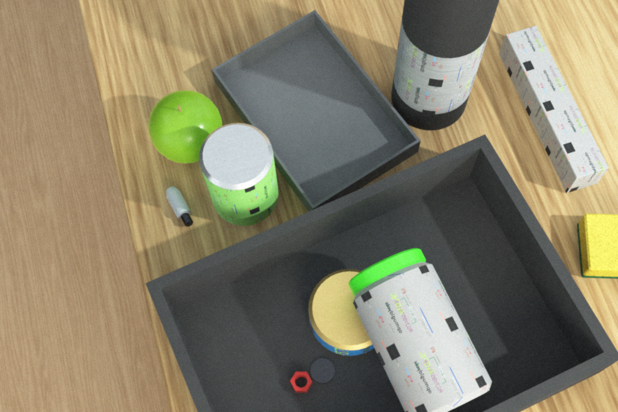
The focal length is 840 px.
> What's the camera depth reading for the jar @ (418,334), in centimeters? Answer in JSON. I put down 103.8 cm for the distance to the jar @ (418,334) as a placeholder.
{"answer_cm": 76.2}
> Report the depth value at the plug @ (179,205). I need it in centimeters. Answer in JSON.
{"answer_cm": 92.3}
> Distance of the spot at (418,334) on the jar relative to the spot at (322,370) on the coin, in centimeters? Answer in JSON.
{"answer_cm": 14.2}
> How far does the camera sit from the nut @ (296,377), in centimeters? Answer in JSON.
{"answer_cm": 85.4}
